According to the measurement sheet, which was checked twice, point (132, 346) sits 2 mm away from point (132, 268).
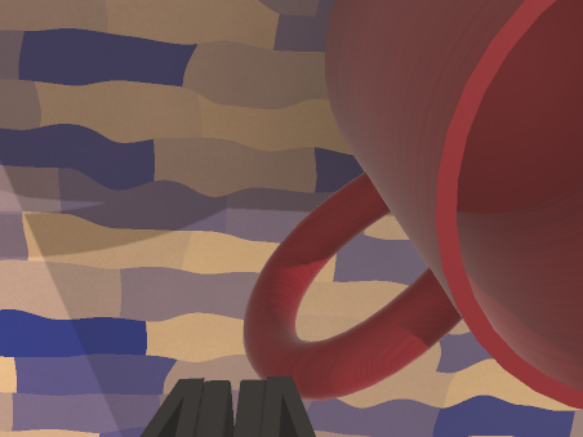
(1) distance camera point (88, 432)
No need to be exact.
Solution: 25 cm
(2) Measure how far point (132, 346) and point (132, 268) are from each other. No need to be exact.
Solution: I think there's been a mix-up: it looks like 2 cm, not 2 mm.
